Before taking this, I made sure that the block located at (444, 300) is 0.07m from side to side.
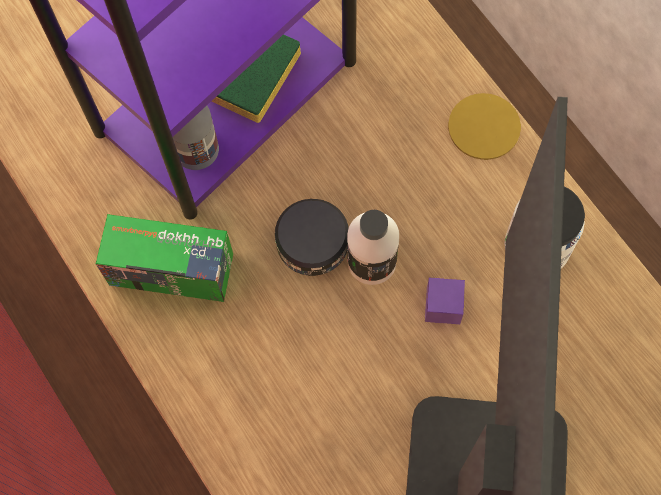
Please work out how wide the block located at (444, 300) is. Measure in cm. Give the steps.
Physical span = 7.0 cm (as stated)
There's nothing to calculate: the width is 7.0 cm.
